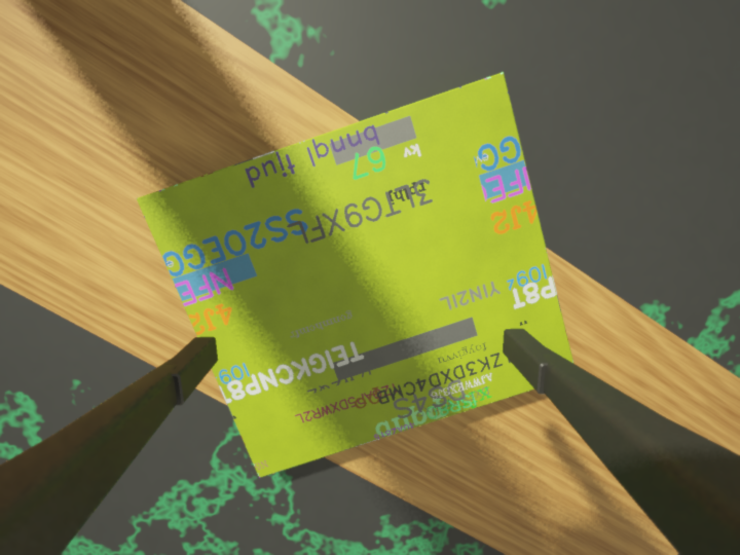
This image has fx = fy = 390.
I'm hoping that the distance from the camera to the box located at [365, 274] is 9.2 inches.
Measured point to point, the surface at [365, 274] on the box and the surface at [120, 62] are 7.5 inches apart.
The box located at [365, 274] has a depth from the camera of 9.3 inches.
